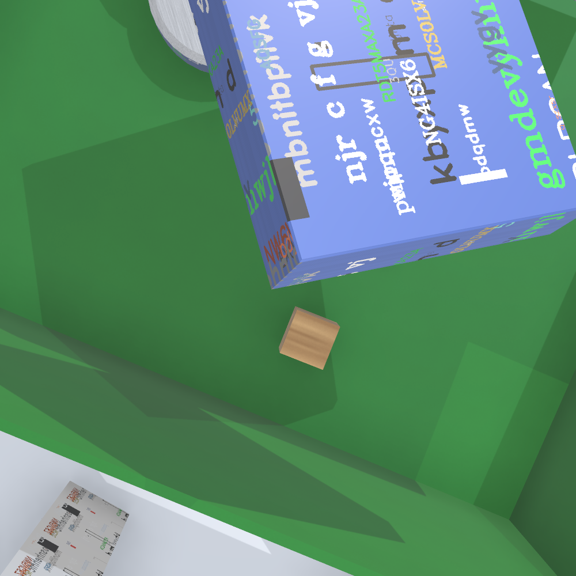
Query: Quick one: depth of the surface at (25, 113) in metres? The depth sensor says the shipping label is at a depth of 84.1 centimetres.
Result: 0.577 m
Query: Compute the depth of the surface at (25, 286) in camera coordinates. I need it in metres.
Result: 0.583 m
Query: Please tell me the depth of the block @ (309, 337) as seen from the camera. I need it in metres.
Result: 0.564 m
